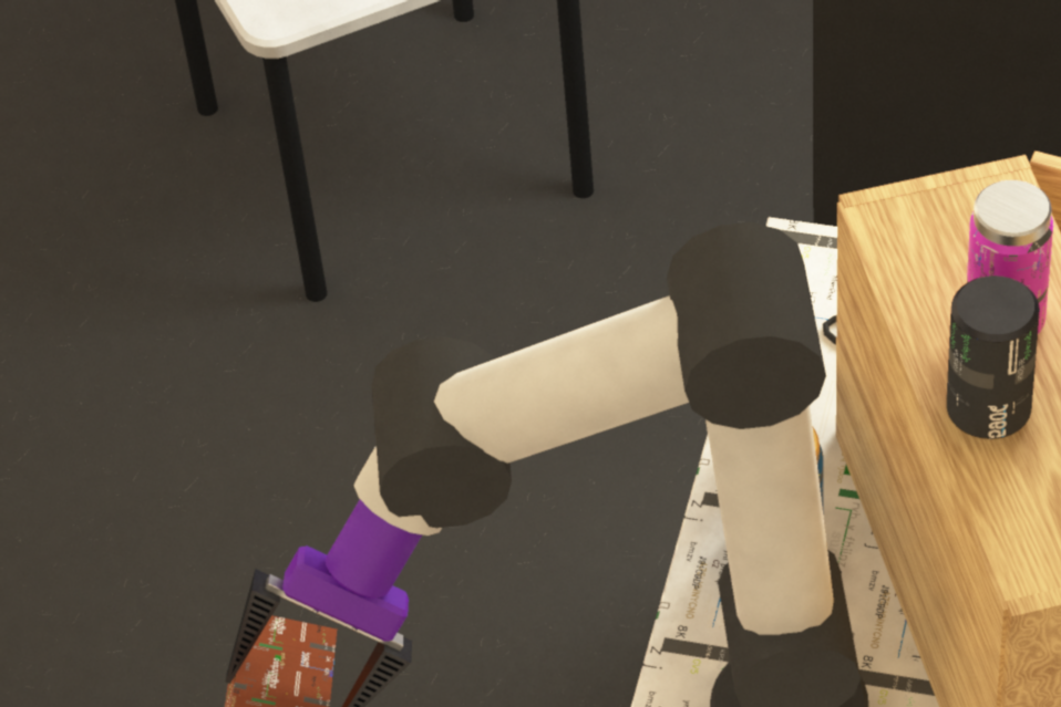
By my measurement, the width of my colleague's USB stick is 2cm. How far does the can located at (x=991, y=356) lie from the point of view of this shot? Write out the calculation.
True span ≈ 6.4 cm
Edges: (948, 355), (1034, 359)
Span in pixels = √((1034 - 948)² + (359 - 355)²) = 86 px
Focal length ≈ 3240 px
Depth = focal length · true span / span in pixels = 3240 · 6.4 / 86 = 241.1 cm
